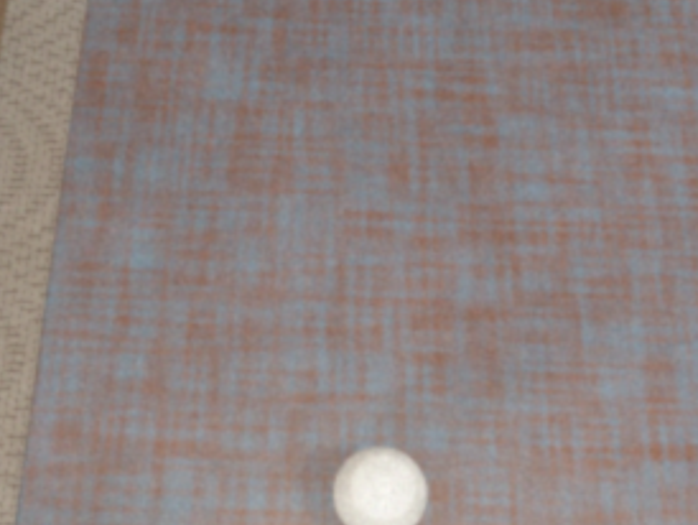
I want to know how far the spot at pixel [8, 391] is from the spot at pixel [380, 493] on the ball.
93.5 centimetres.
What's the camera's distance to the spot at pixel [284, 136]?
48.3 centimetres.
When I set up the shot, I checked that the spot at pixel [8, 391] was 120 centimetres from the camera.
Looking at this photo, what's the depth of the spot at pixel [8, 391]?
120 centimetres.
